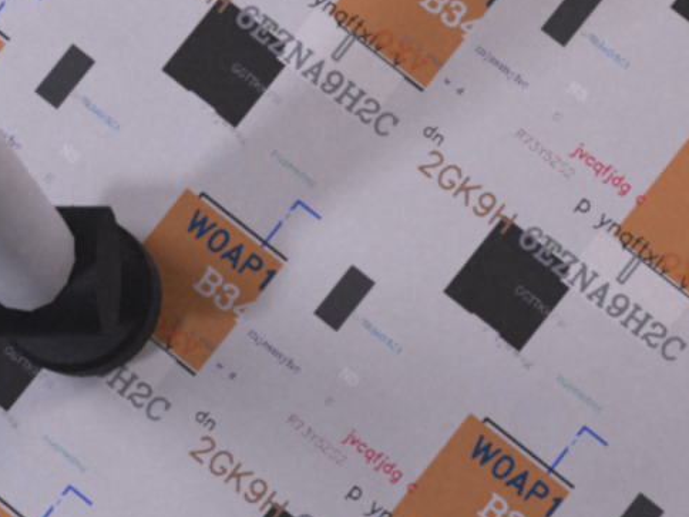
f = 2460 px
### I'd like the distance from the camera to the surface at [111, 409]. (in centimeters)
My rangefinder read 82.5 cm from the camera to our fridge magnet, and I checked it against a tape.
about 122.5 cm

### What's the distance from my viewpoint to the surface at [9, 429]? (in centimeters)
about 122.8 cm

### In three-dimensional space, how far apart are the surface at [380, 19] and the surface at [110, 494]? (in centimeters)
about 27.3 cm

